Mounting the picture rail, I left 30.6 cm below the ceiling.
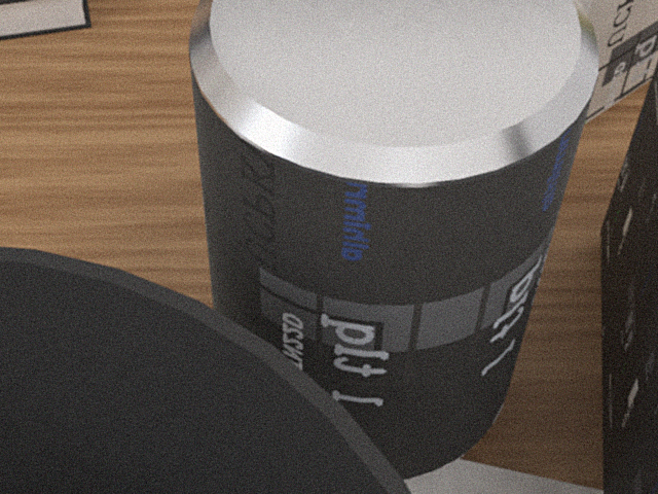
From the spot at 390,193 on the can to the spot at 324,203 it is 1.2 cm.
